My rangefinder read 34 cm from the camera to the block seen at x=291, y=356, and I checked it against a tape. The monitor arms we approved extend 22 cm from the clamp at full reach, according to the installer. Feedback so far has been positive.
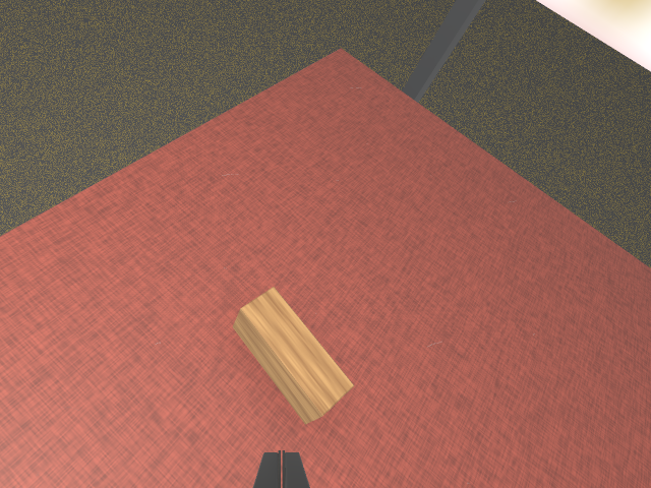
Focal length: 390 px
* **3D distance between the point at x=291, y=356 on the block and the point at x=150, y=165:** 28.9 cm
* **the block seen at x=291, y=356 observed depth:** 34 cm
